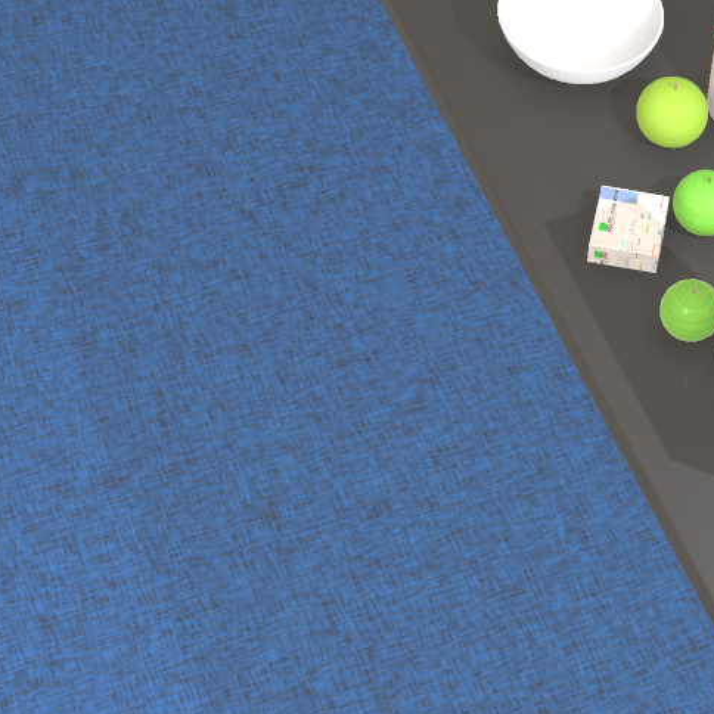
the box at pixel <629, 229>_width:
0.07 m
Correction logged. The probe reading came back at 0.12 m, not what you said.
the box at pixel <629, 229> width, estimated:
0.12 m
